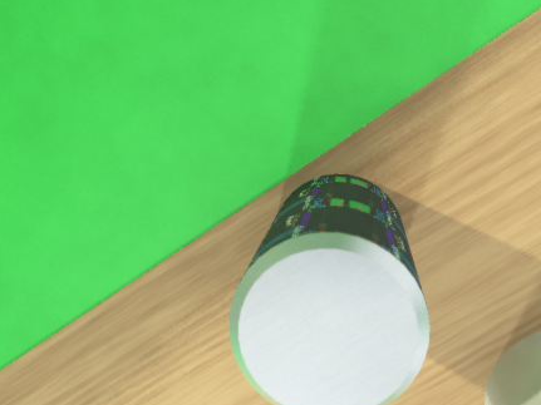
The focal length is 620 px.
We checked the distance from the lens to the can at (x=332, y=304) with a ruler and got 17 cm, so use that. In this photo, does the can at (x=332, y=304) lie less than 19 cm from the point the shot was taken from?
yes
